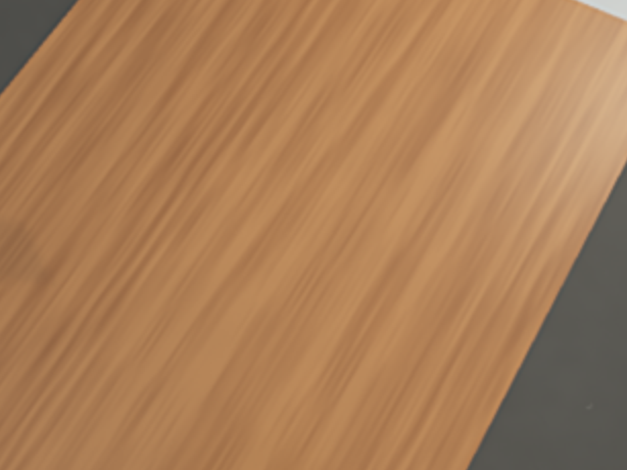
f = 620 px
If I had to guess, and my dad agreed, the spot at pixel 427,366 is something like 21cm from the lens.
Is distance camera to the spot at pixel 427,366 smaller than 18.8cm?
No

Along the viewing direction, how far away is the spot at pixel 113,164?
Its depth is about 24.7cm.

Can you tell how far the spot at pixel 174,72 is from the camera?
Estimated at 26.6cm.

